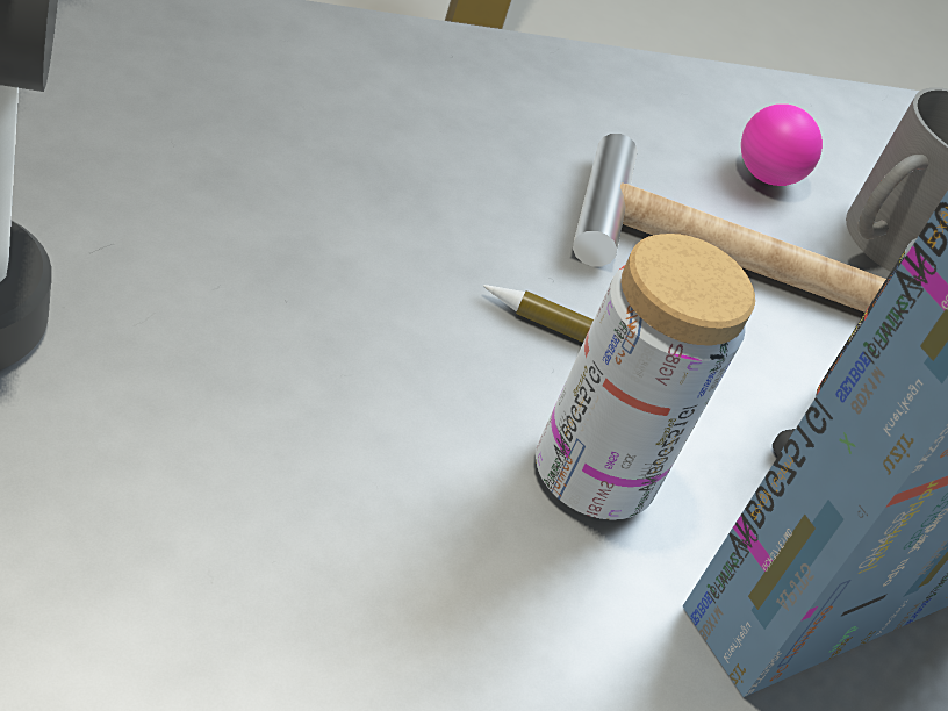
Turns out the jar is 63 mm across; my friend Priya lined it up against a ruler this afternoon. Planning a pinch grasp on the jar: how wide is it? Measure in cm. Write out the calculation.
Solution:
True size ≈ 6.3 cm (your figure)
There's nothing to calculate: the width is 6.3 cm.
